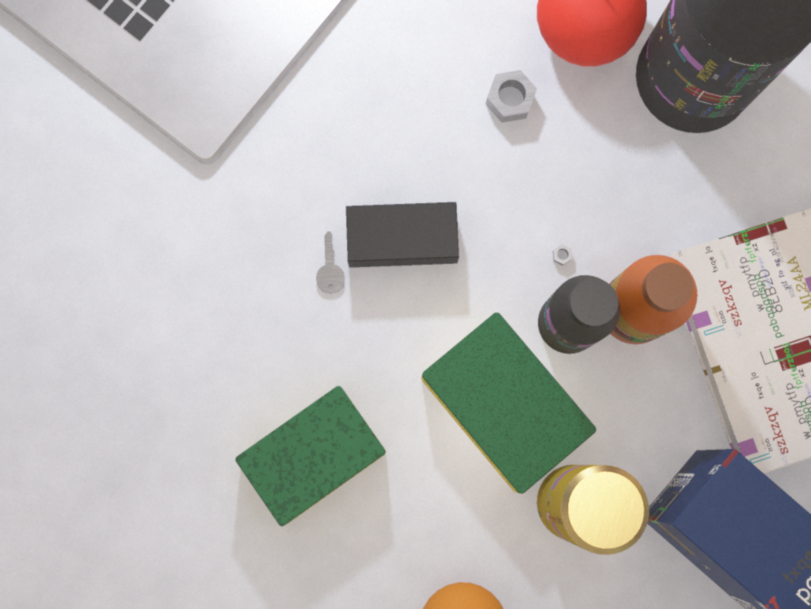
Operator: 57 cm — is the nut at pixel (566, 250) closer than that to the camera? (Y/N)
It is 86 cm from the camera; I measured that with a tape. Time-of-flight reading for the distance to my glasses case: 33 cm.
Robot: N
